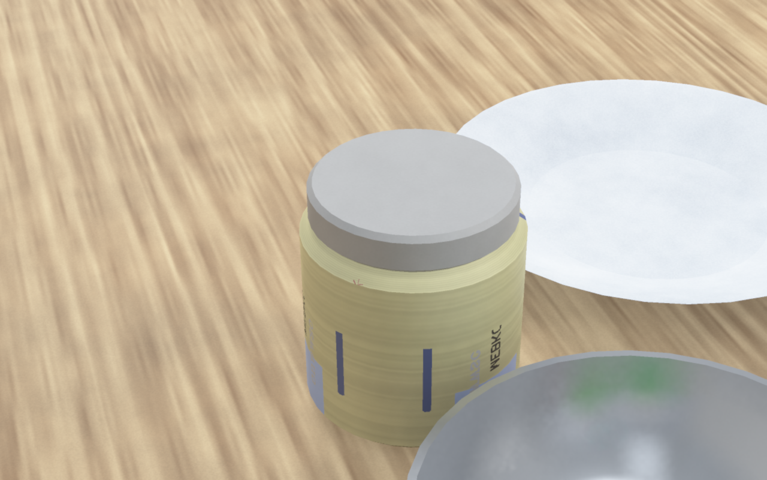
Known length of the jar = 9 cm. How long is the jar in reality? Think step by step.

Physical size ≈ 9.0 cm (as stated)
Answer: 9.0 cm
